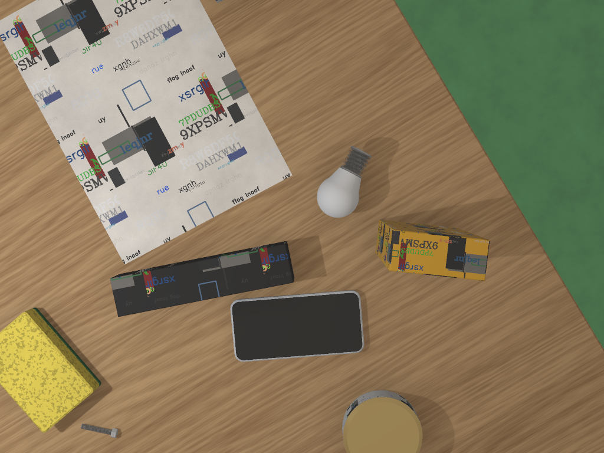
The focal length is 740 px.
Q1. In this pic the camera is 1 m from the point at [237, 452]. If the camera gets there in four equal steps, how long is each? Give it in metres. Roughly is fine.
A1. 0.25 m

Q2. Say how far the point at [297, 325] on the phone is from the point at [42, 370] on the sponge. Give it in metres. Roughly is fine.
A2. 0.34 m

